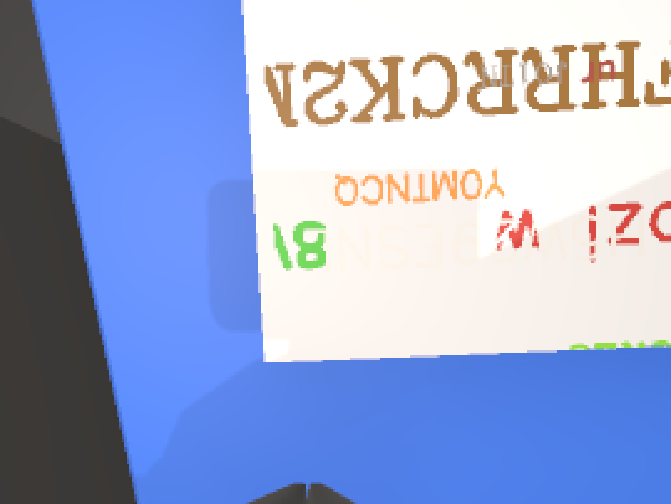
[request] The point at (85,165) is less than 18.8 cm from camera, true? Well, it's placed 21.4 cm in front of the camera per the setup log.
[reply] No
